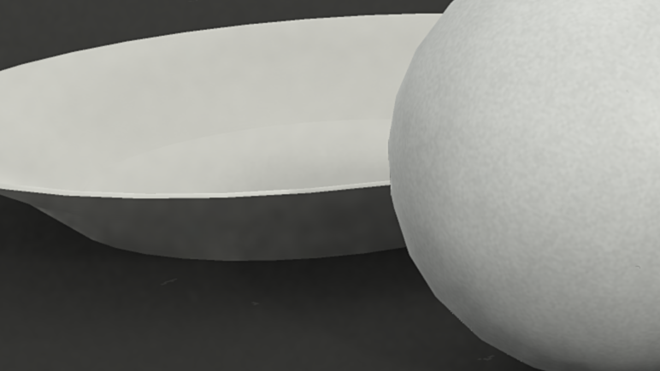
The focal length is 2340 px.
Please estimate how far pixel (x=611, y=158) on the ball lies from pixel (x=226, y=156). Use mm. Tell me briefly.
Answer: Approximately 193 millimetres.
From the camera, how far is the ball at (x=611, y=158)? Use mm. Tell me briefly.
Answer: About 320 millimetres.
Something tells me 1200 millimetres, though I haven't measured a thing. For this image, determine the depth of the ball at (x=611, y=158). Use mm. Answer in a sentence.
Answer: The ball at (x=611, y=158) sits about 320 millimetres away.
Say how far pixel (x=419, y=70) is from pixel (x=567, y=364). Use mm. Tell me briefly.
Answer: Approximately 48 millimetres.
